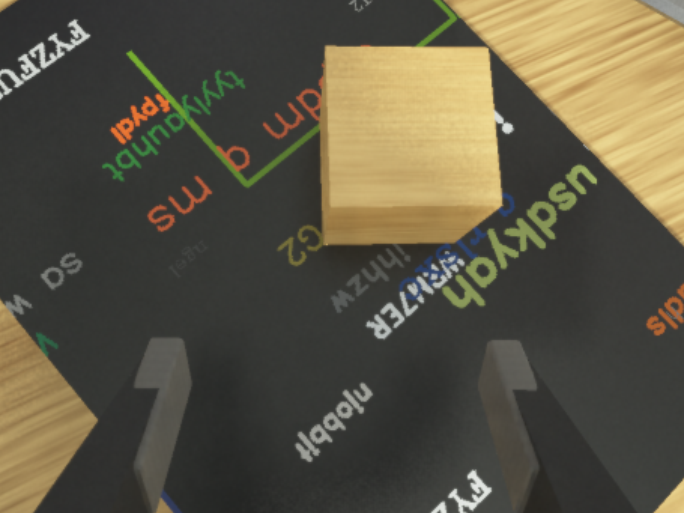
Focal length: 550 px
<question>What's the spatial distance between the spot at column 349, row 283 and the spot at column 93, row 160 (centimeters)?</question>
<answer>About 8.6 centimetres</answer>
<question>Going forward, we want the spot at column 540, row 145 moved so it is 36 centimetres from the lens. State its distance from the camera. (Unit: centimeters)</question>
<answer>About 17.9 centimetres</answer>
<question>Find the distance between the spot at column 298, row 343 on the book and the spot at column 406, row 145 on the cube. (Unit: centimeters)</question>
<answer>About 6.6 centimetres</answer>
